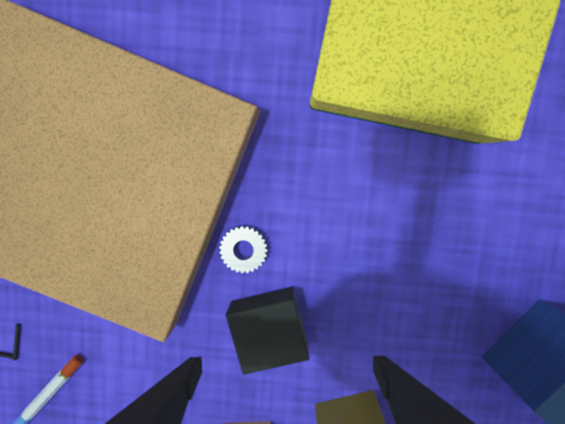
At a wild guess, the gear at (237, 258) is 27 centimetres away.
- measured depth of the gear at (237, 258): 21 centimetres
